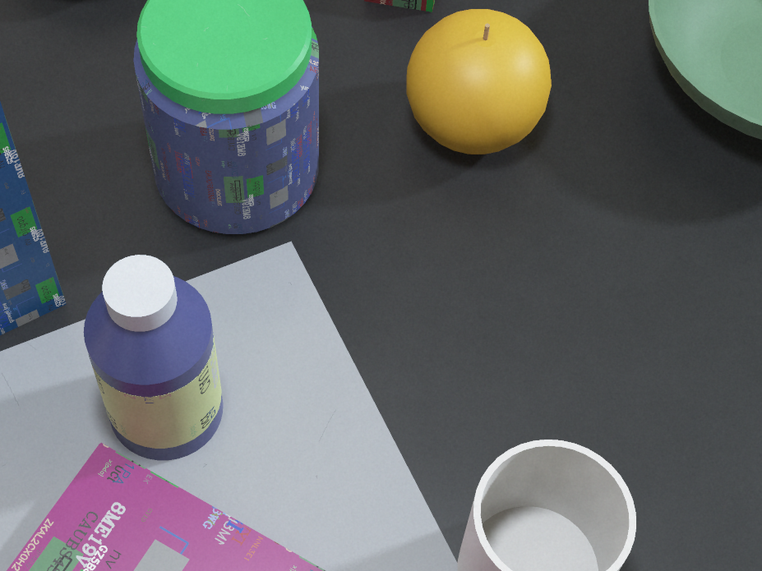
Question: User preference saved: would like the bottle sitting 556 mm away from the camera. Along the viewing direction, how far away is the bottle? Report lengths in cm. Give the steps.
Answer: Actual size ≈ 5.4 cm
Endpoints: (92, 367), (214, 347)
Size in pixels = √((214 - 92)² + (367 - 347)²) = 124 px
Focal length ≈ 1390 px
Depth = focal length × actual size / size in pixels = 1390 × 5.4 / 124 = 60.5 cm
